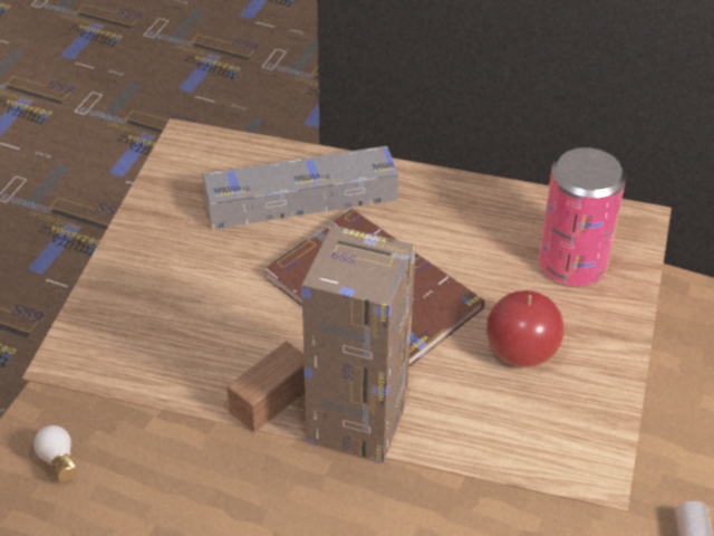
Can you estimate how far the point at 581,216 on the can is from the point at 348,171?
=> 25.1 cm or so.
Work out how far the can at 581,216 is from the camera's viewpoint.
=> Approximately 119 cm.
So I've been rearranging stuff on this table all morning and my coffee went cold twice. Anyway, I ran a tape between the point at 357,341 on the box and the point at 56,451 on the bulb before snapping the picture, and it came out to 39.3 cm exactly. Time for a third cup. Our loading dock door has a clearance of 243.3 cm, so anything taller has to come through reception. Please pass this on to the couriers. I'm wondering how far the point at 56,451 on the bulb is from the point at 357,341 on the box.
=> No need to estimate: it's 39.3 cm.
